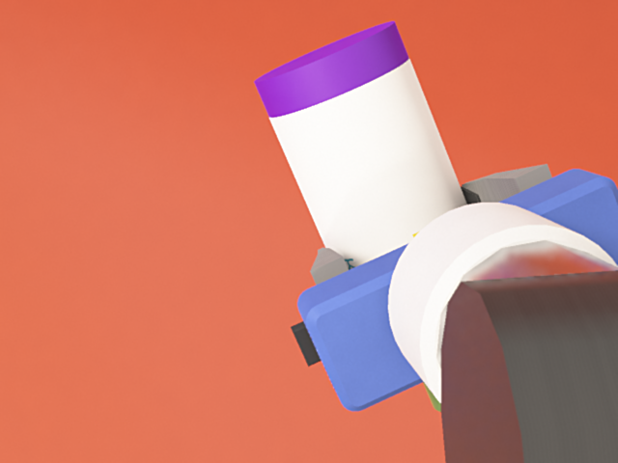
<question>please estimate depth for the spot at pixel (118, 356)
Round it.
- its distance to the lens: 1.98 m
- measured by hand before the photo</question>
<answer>1.98 m</answer>
